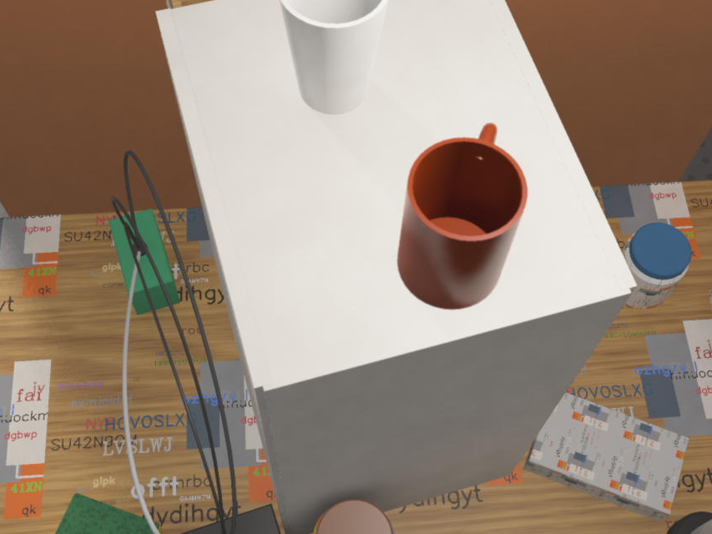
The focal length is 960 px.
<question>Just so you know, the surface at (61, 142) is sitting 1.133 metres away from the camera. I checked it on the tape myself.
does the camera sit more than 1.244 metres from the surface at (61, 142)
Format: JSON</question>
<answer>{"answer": false}</answer>
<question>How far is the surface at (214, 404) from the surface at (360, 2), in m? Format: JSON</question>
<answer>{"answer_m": 0.467}</answer>
